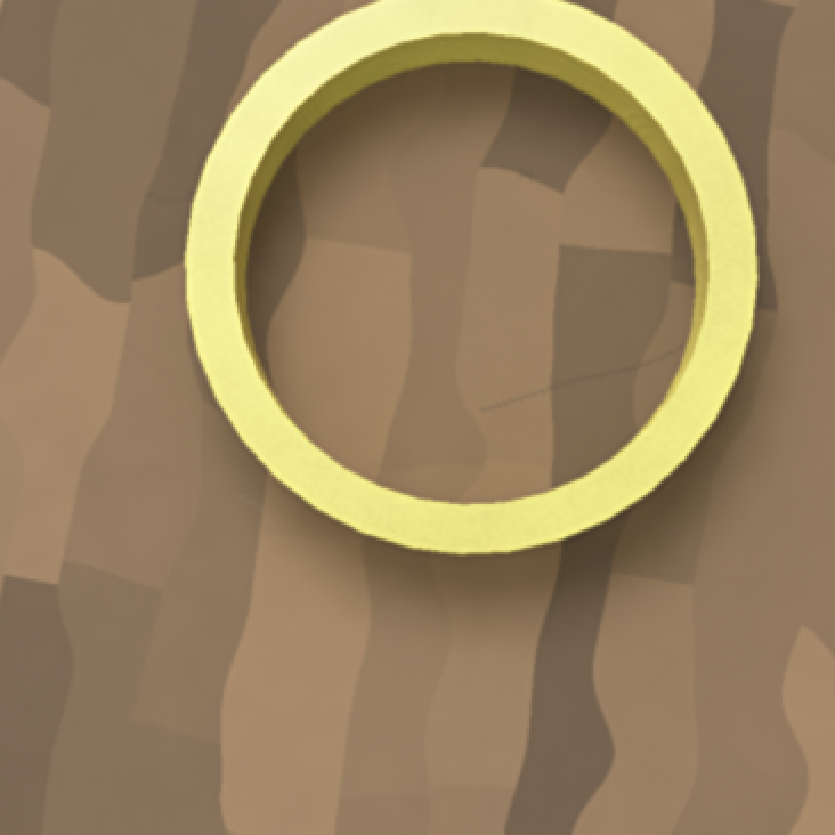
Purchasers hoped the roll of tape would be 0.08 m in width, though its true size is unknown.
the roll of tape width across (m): 0.09
